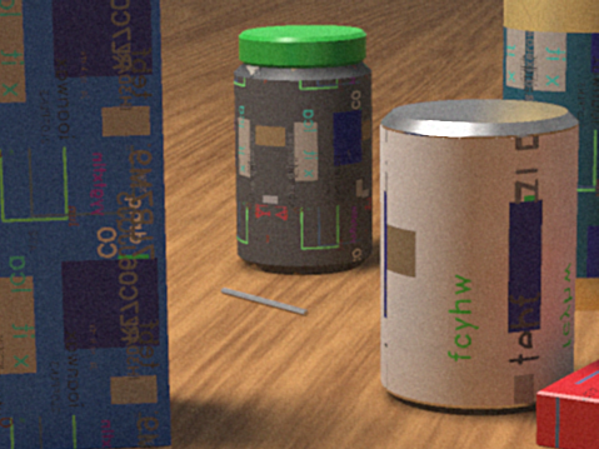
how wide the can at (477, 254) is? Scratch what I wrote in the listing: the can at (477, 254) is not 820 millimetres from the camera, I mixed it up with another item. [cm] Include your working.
Depth ≈ 79.4 cm
Edge pixels: (380, 258), (575, 258)
Size in the image = 575 - 380 = 195 px
Focal length ≈ 2110 px
True size = depth * size in the image / focal length = 79.4 * 195 / 2110 = 7.3 cm
